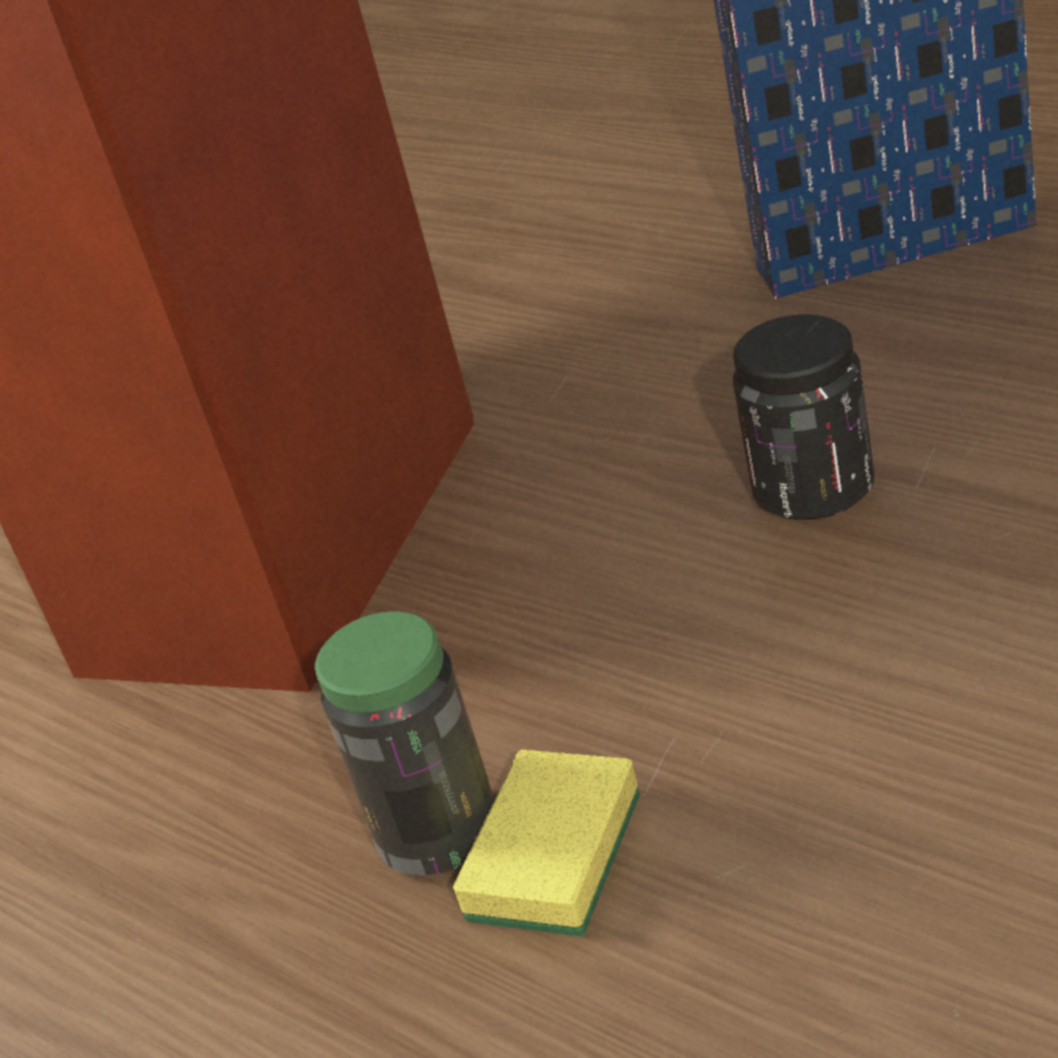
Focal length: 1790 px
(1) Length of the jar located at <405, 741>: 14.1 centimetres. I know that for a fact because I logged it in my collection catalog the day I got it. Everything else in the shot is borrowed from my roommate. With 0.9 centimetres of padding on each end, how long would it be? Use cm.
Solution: 15.9
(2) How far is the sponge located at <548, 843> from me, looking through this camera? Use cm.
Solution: 91.3
